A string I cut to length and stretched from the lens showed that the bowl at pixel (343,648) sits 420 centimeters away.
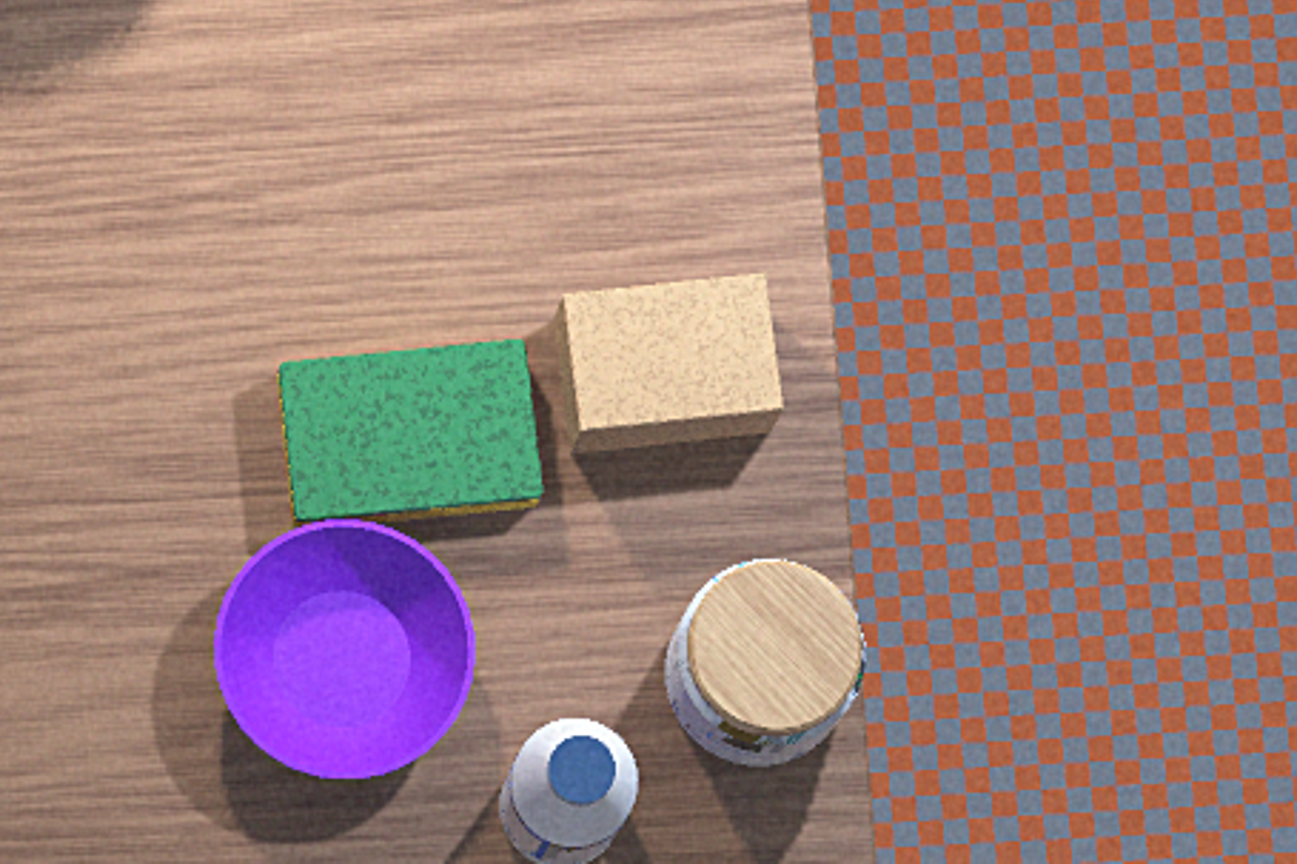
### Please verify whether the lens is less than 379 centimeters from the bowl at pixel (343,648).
No

